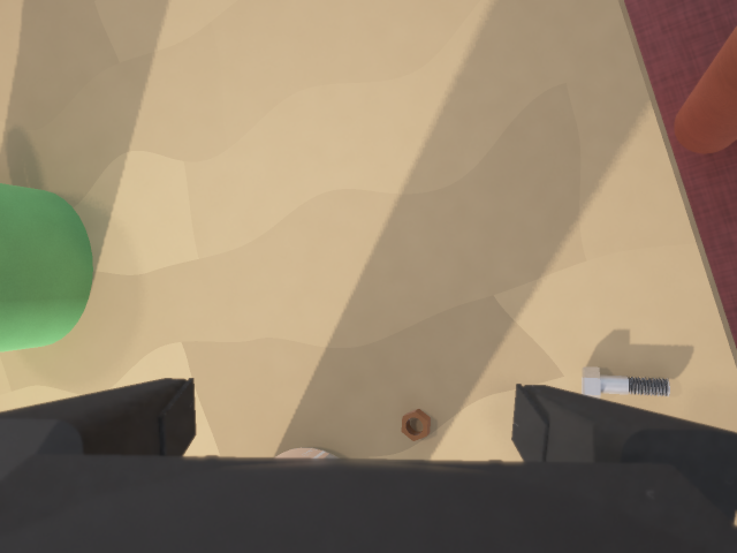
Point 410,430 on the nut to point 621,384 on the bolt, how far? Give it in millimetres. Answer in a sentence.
In the real scene, point 410,430 on the nut and point 621,384 on the bolt are separated by 74 mm, point to point.
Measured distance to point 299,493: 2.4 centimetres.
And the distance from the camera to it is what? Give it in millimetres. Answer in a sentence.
Measured from the camera, point 299,493 is 24 mm away.
